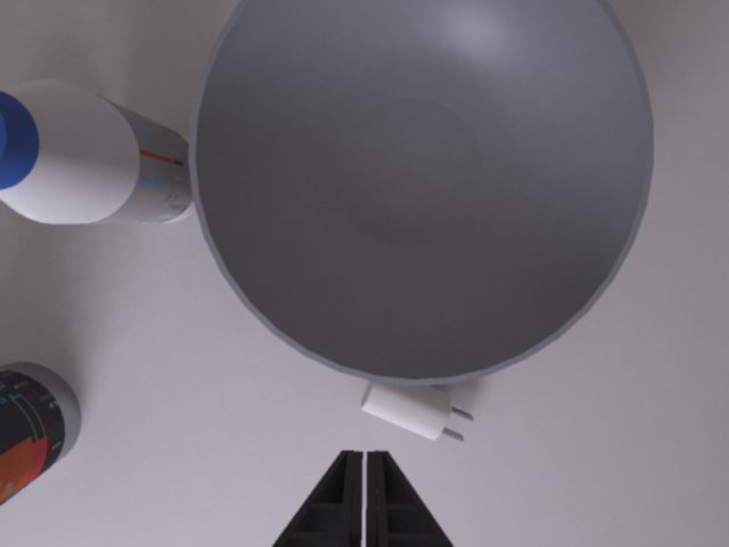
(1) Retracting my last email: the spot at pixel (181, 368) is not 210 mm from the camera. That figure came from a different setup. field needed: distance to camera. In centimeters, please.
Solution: 27.4
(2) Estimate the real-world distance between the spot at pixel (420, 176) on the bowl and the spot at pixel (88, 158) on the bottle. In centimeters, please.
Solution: 15.7
